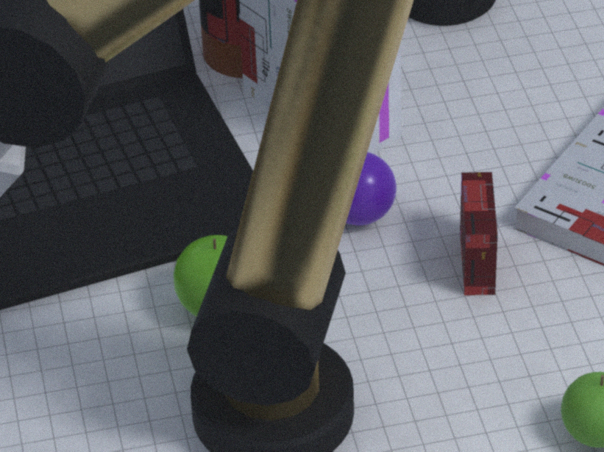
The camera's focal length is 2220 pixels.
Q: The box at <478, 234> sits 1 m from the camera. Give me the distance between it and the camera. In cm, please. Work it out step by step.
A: Distance = 100.0 cm (as stated)
Answer: 100.0 cm
